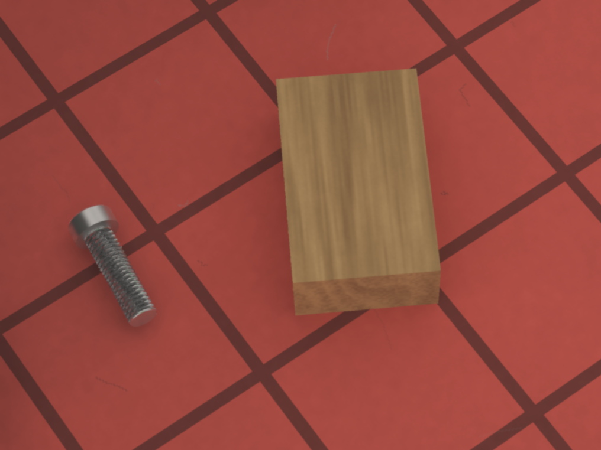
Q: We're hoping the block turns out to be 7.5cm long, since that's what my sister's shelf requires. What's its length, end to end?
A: 6.4cm or so.
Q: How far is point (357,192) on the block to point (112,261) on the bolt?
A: Estimated: 6.6cm.
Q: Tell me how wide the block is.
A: I'd estimate 3.8cm.
